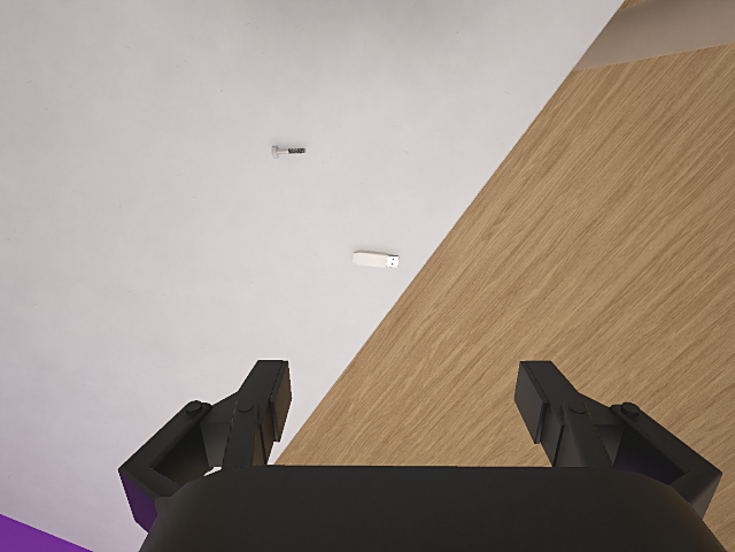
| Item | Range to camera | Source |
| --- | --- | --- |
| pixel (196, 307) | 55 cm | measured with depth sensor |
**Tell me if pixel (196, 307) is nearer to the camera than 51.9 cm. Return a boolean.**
false

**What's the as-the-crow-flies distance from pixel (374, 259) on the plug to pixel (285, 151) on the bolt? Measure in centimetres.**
I get 16.3 cm.

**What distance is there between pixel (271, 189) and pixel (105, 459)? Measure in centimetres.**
I get 53.4 cm.

